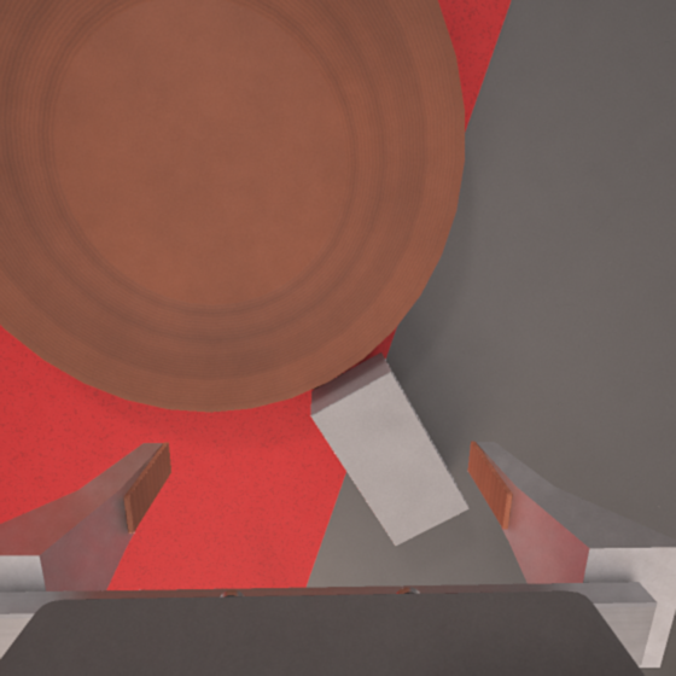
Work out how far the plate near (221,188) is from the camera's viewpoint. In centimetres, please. 17.4 centimetres
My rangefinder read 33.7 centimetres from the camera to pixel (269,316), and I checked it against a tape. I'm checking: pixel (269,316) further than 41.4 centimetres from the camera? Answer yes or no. no
